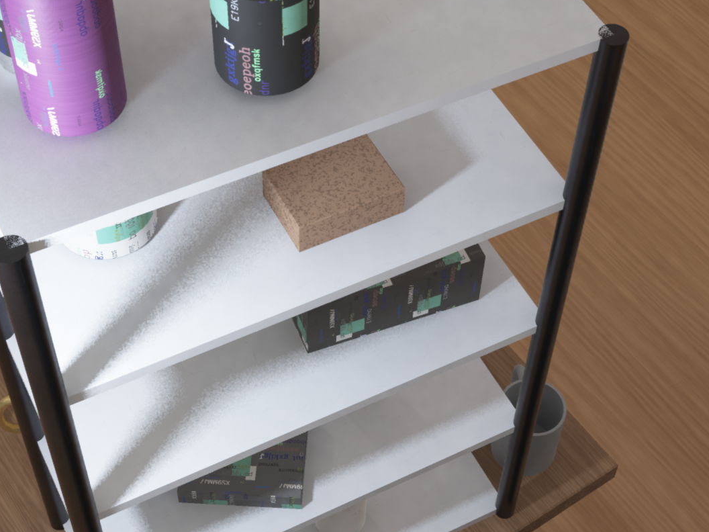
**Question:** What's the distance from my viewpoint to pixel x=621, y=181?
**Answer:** 2834 mm

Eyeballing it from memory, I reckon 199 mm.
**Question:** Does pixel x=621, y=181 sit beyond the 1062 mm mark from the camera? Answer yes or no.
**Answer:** yes

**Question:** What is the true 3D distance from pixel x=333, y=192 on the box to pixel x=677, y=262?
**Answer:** 1827 mm

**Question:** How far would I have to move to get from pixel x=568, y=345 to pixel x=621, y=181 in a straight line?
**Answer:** 446 mm

